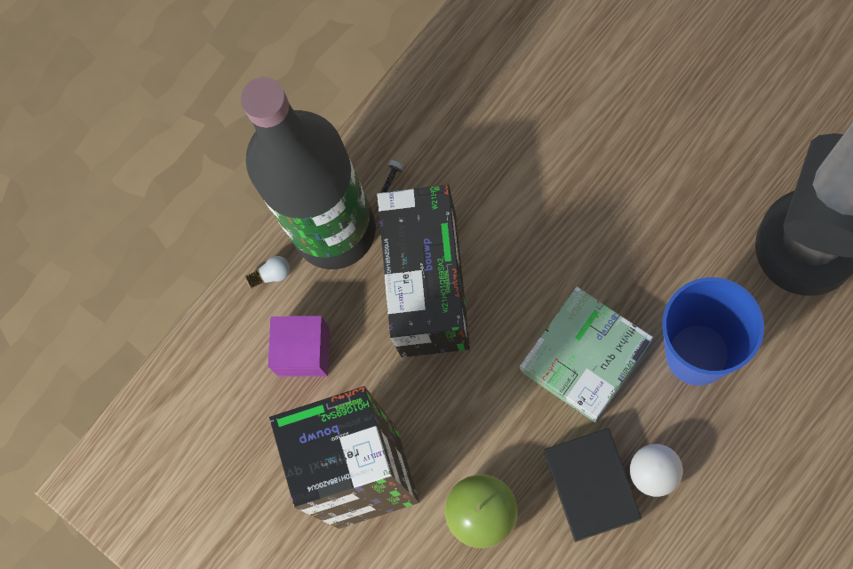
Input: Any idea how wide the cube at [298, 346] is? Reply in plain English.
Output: I'd estimate 5 cm.
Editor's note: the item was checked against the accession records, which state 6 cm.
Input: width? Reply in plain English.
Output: 6 cm
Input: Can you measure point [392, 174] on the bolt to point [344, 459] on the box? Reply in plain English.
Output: Straight line: 41 cm.
